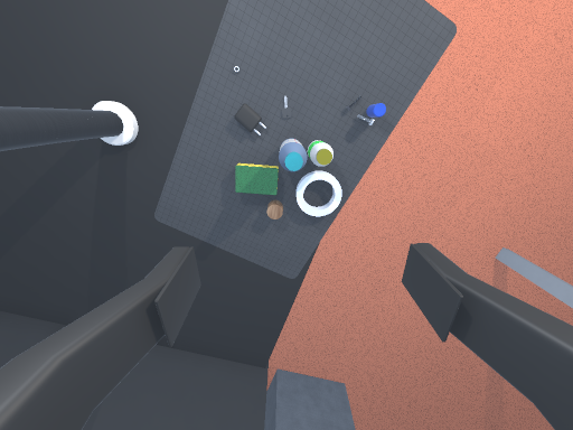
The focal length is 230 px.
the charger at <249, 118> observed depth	50 cm
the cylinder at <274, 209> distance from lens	56 cm
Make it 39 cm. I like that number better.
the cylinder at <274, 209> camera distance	56 cm
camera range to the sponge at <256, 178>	53 cm
